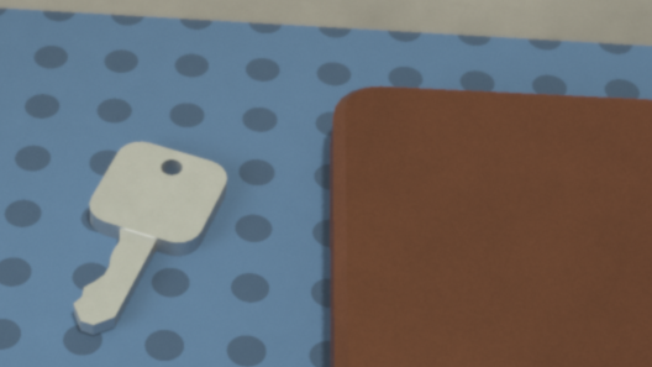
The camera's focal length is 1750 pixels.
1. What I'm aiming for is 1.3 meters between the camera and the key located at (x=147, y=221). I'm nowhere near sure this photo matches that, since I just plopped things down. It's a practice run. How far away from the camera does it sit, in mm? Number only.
310
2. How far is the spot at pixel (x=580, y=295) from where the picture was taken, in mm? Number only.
294
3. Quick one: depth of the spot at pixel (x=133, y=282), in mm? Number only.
301
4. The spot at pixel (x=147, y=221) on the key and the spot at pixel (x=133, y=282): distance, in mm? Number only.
14
